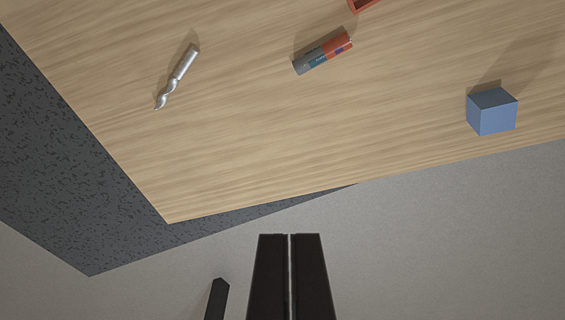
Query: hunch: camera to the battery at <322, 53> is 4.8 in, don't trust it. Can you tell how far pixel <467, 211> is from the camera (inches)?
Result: 52.3
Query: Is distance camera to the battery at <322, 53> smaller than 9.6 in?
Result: no
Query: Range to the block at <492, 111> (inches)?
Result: 13.4
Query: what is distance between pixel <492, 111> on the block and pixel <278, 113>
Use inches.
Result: 9.5
